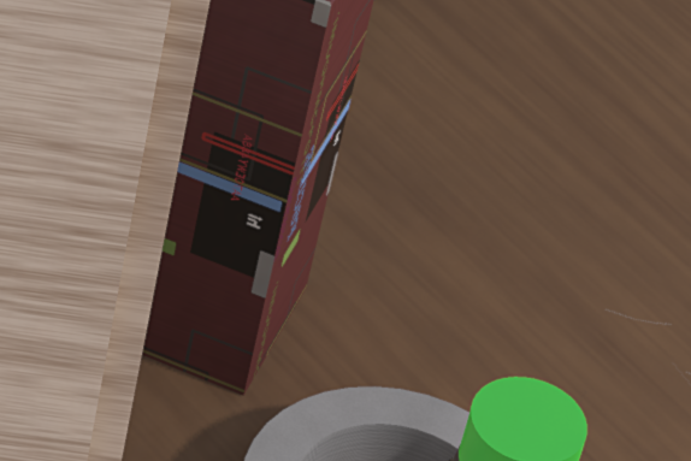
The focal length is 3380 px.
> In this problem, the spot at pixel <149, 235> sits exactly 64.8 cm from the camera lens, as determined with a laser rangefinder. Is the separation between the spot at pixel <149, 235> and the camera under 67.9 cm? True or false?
true
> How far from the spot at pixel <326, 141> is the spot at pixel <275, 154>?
4.3 cm
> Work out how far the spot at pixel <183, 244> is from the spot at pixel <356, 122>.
16.3 cm
